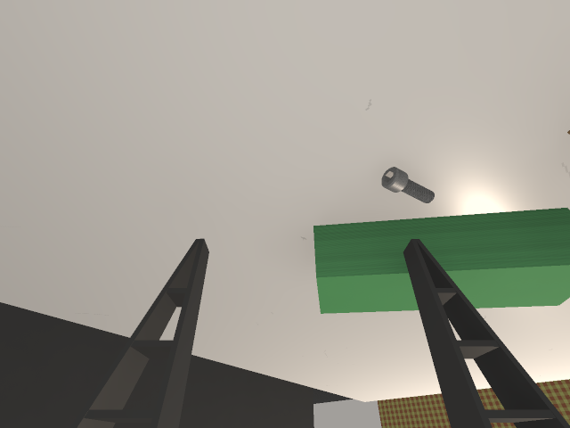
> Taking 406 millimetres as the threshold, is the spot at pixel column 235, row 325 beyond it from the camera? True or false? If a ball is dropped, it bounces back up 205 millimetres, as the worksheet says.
False
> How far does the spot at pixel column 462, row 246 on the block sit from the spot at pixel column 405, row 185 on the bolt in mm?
42
